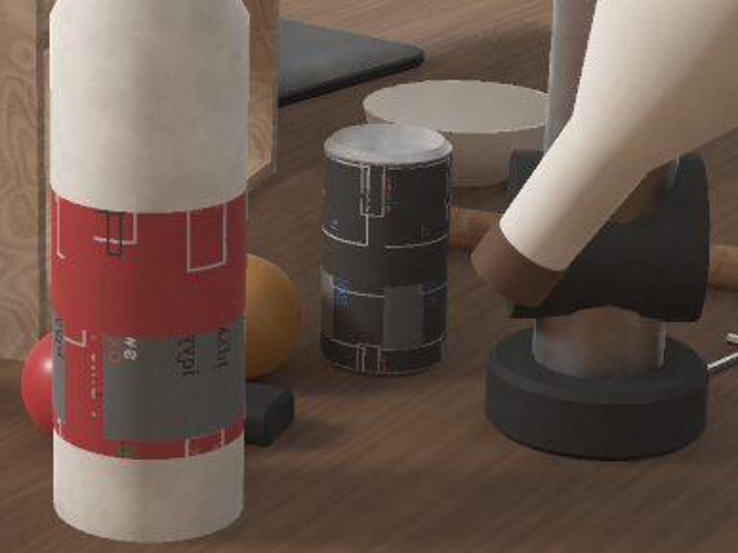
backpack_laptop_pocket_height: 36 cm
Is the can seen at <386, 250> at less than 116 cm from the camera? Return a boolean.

False

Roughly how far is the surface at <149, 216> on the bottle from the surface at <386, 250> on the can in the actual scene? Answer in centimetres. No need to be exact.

25

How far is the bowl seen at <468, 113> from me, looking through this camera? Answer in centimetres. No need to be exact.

179

